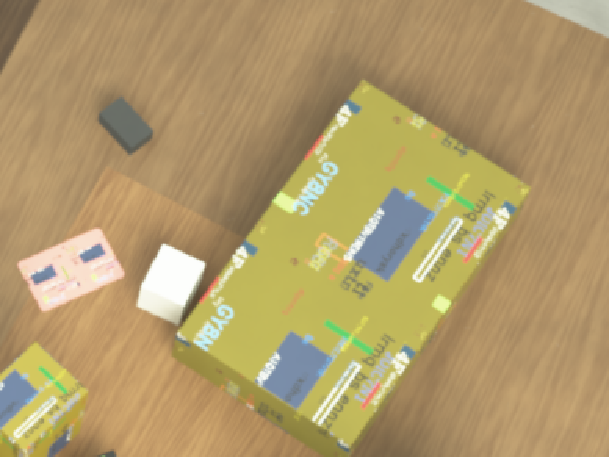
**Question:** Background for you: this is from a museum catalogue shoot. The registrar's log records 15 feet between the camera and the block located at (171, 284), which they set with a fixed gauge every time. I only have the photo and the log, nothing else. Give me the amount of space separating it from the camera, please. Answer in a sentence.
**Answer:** It's 15 feet away.

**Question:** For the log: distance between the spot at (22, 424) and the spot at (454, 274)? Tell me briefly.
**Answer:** 2 feet

